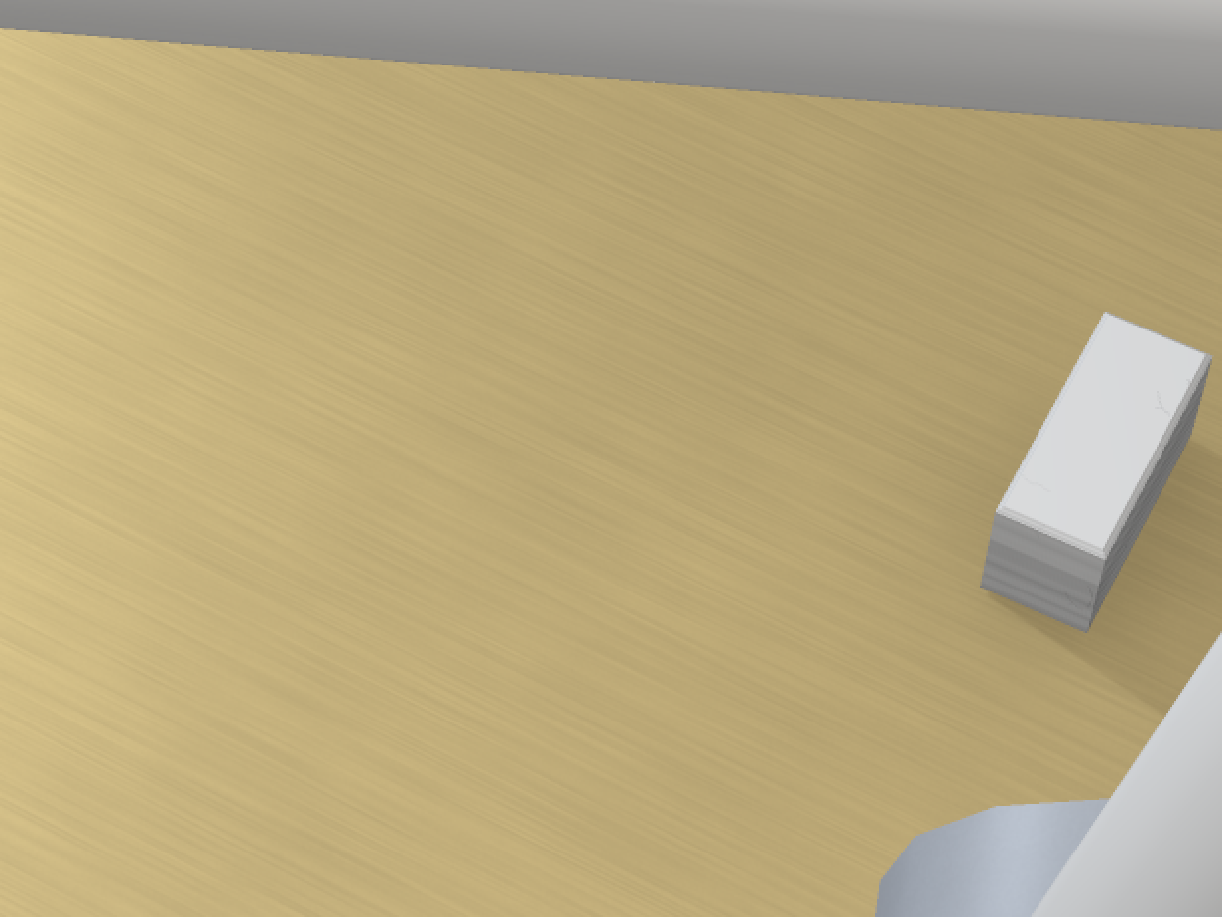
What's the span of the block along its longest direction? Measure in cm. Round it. 6 centimeters.
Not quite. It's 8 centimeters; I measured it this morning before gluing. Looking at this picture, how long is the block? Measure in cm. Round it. 8 centimeters.
